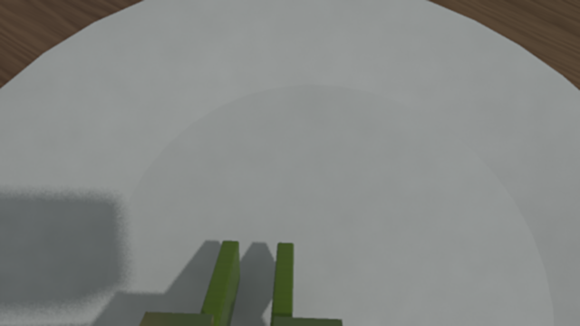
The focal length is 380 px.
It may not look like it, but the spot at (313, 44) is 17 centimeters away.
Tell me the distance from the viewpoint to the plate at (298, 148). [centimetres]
15 centimeters.
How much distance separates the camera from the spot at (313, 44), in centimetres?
17 centimeters.
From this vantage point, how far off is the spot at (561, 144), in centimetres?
16 centimeters.
